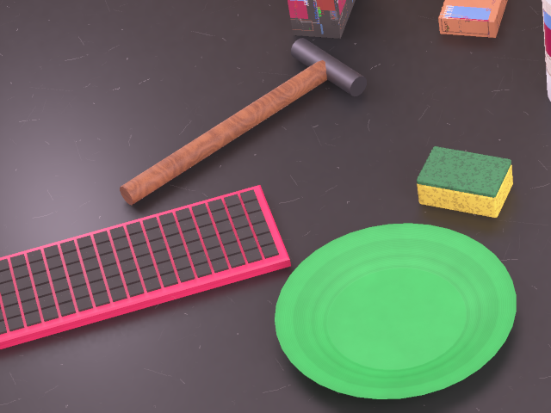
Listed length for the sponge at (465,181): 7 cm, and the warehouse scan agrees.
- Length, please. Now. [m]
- 0.07 m
